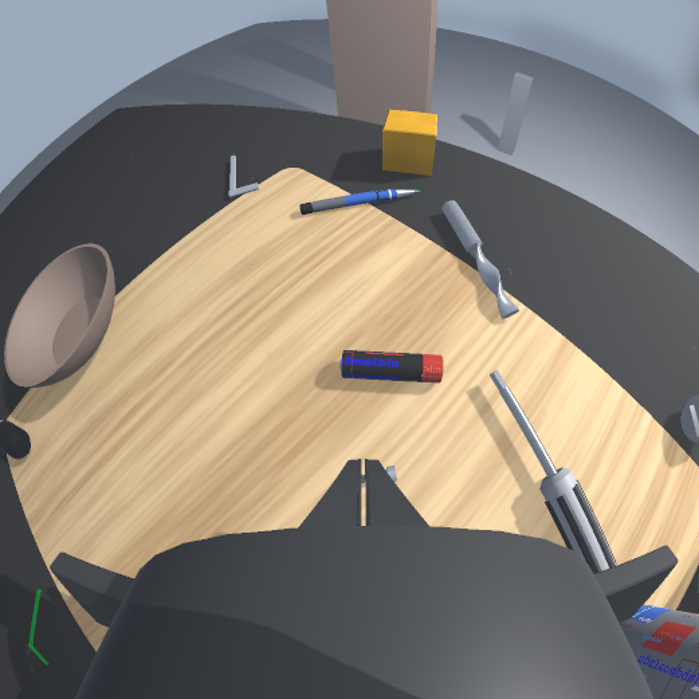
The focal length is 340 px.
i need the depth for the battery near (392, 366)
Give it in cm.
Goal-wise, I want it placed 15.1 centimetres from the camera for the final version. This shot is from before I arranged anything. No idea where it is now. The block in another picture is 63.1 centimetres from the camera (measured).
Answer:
16.5 centimetres
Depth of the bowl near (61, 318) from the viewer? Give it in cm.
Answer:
21 centimetres
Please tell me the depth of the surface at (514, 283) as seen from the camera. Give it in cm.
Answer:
20 centimetres
